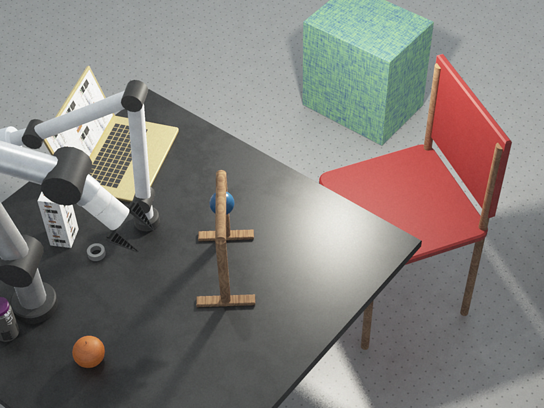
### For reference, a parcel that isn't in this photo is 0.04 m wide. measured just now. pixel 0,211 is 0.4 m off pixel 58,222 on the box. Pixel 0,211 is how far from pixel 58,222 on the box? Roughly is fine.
0.4 m

